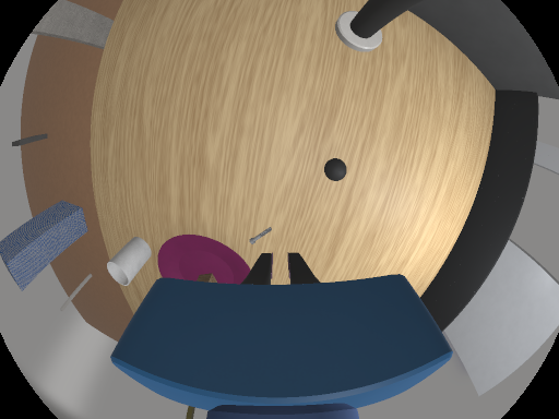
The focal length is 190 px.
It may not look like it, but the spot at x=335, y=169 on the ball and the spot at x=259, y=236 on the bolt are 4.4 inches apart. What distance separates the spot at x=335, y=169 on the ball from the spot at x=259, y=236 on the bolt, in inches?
4.4

